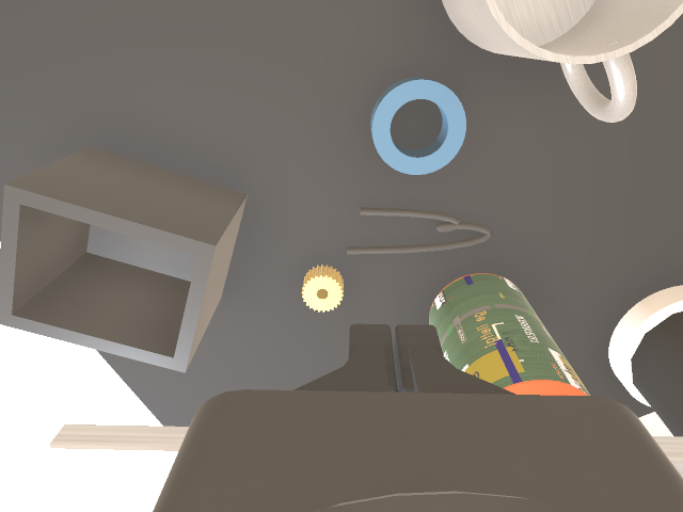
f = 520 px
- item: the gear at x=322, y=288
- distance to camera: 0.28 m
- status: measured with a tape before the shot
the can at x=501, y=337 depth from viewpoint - 0.228 m
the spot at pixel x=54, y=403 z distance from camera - 1.198 m
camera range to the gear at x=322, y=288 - 0.28 m
